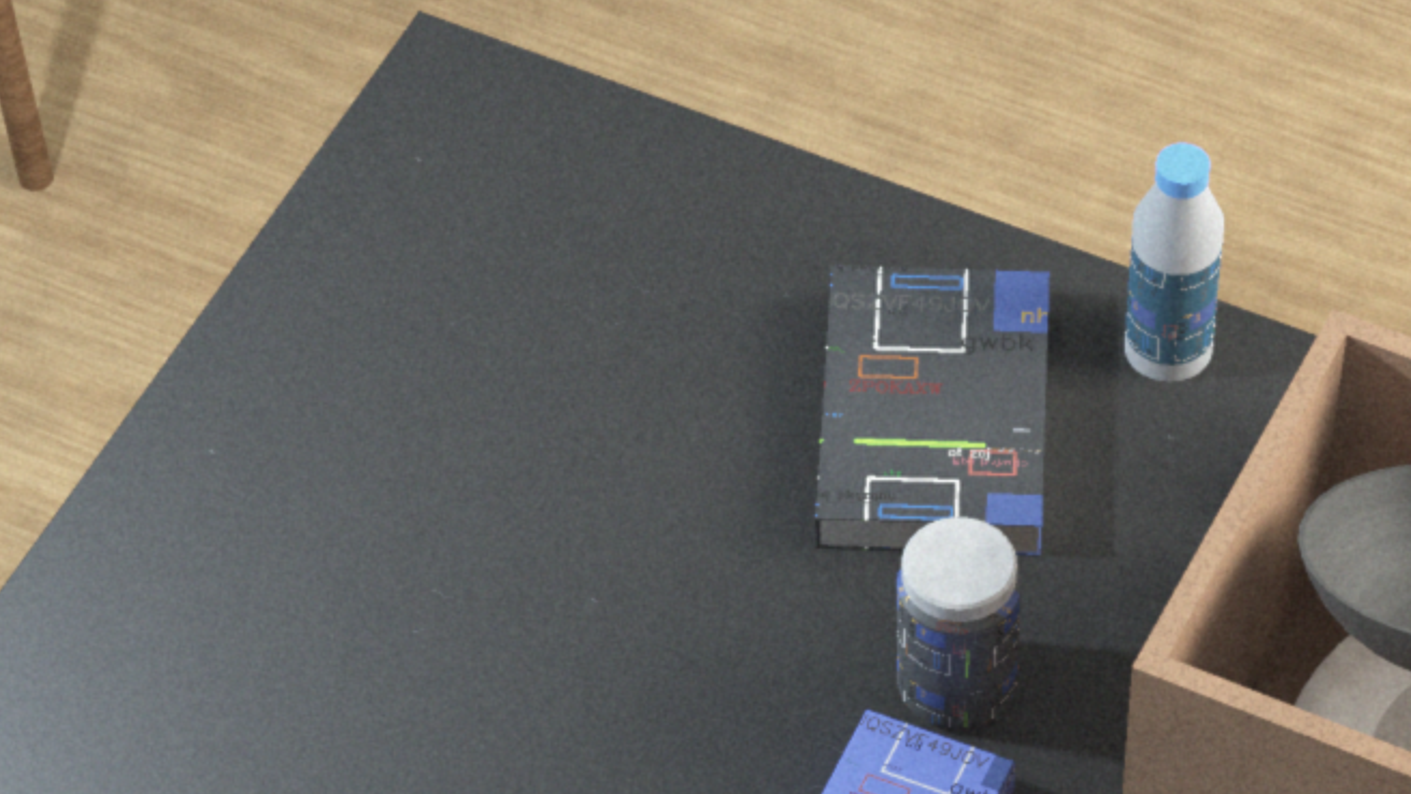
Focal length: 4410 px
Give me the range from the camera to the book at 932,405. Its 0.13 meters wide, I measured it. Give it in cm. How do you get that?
Physical size = 13.0 cm, as given
Edge pixels: (824, 406), (1043, 414)
Apparent size = sqrt((1043 - 824)**2 + (414 - 406)**2) = 219 px
Depth = focal length * physical size / apparent size = 4410 * 13.0 / 219 = 261.8 cm
